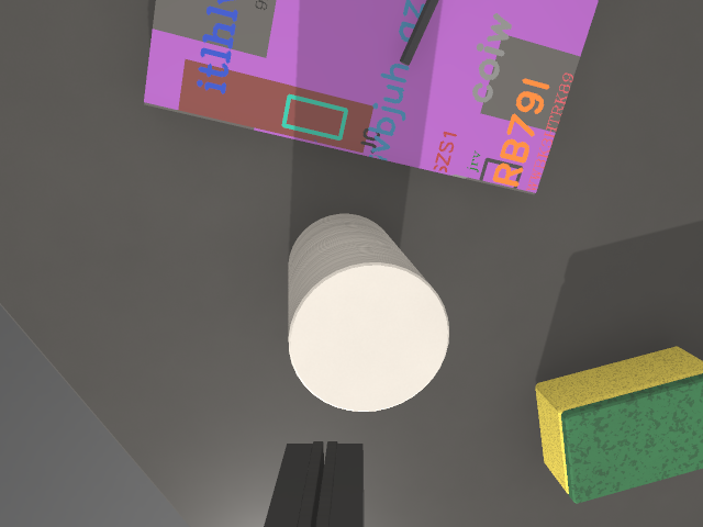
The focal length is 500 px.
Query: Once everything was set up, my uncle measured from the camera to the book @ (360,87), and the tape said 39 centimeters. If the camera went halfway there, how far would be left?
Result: 19.5 centimeters
